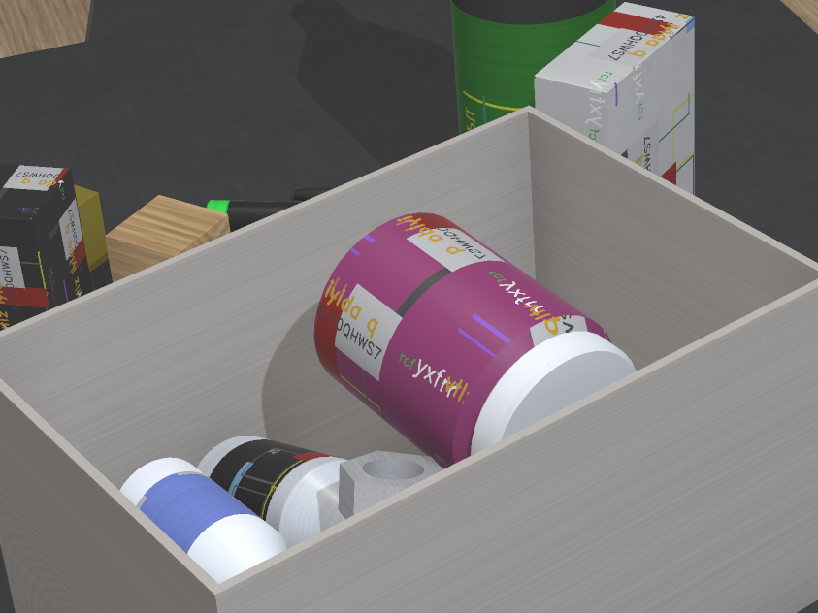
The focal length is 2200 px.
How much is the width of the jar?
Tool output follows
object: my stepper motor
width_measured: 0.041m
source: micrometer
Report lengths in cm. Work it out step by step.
Distance from the camera ≈ 90.0 cm
Opposite edges: (394, 428), (523, 272)
Size in the image = √((523 − 394)² + (428 − 272)²) = 202 px
True size = distance from the camera × size in the image ÷ focal length = 90.0 × 202 ÷ 2200 = 8.3 cm
